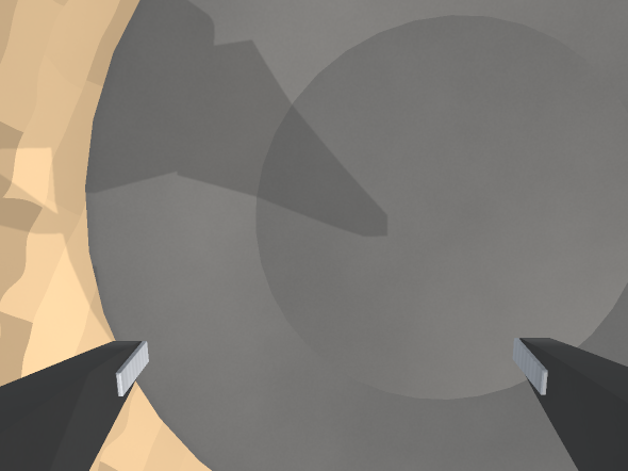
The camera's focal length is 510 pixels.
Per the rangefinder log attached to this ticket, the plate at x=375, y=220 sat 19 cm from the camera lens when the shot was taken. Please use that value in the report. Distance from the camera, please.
19 cm.
